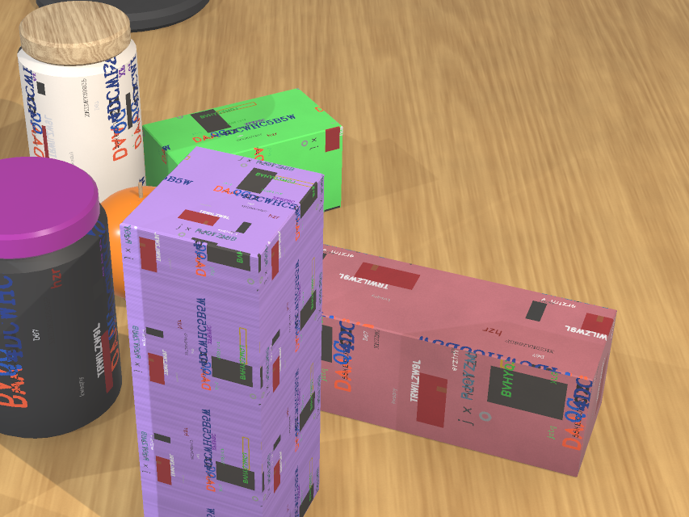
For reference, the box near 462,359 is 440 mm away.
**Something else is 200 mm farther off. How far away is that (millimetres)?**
640 mm

